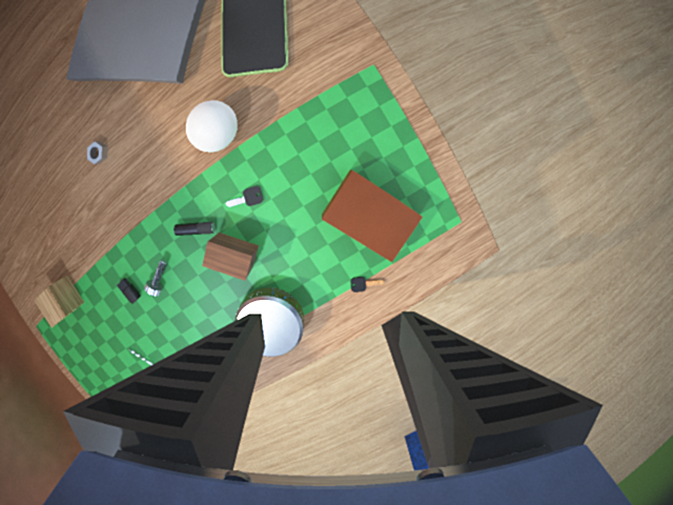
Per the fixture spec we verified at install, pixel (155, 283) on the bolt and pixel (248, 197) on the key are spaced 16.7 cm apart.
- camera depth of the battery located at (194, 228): 36.9 cm
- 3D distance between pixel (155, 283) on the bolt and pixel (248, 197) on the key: 16.7 cm
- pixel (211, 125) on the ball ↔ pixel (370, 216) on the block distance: 19.1 cm
